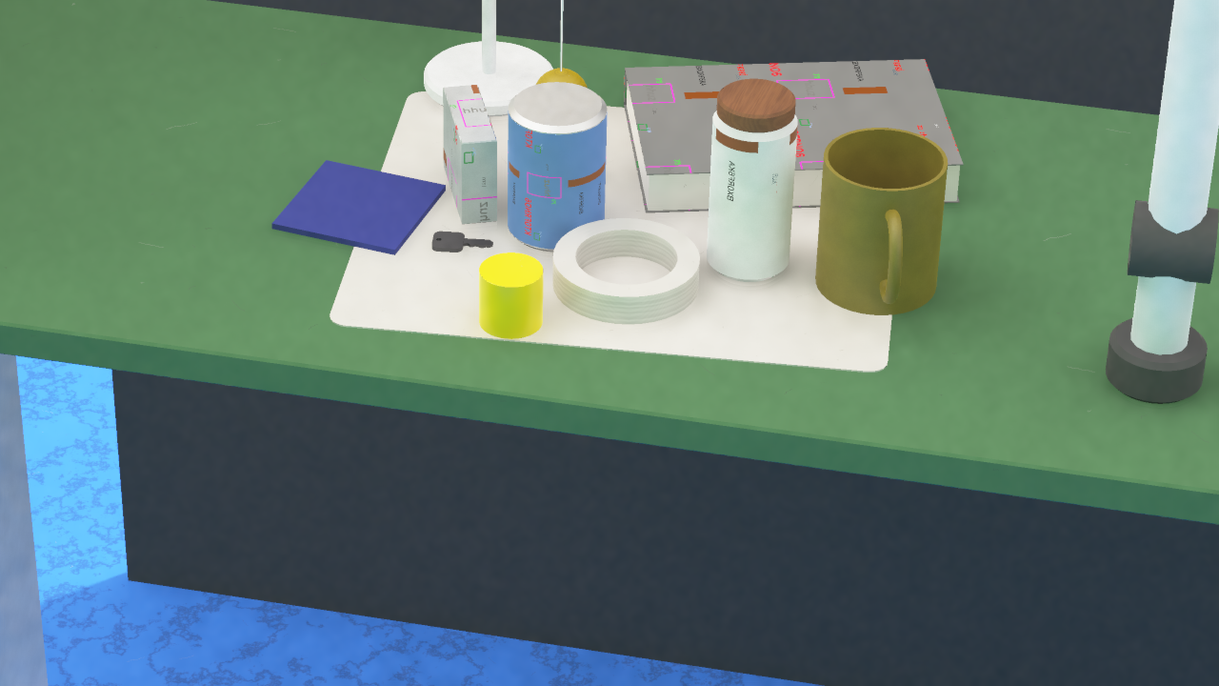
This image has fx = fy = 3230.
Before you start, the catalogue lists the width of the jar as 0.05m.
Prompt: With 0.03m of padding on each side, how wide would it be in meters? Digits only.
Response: 0.11

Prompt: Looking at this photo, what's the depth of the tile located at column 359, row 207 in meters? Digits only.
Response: 2.04

